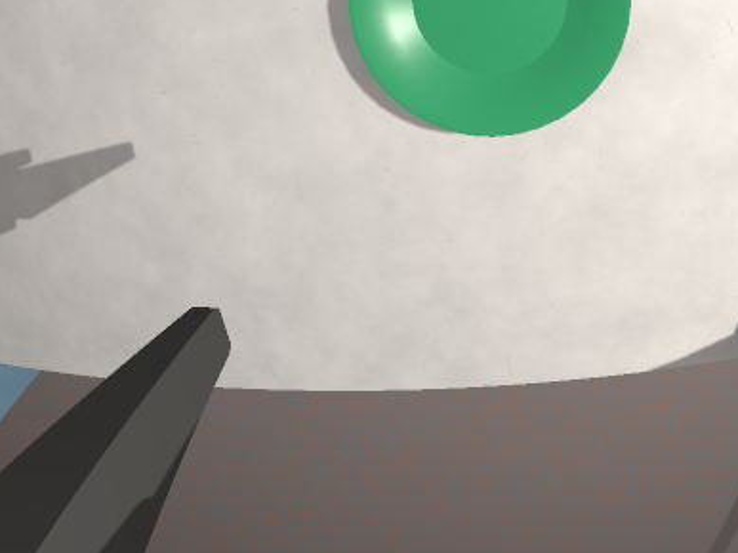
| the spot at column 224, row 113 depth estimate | 42.6 centimetres |
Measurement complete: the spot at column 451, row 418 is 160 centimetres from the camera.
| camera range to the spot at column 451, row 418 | 160 centimetres |
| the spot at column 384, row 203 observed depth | 44.8 centimetres |
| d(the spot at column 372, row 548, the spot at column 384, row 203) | 204.1 centimetres |
